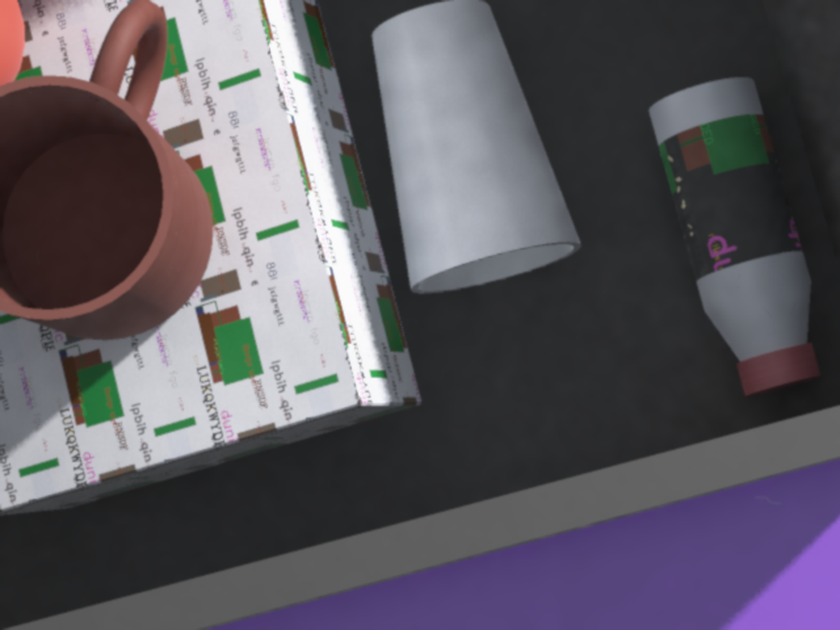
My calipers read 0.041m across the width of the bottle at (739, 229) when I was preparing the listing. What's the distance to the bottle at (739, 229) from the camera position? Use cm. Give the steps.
Real size ≈ 4.1 cm, as given
Edges: (687, 251), (793, 221)
Size in pixels = √((793 - 687)² + (251 - 221)²) = 110 px
Focal length ≈ 1880 px
Depth = focal length × real size / size in pixels = 1880 × 4.1 / 110 = 70.1 cm
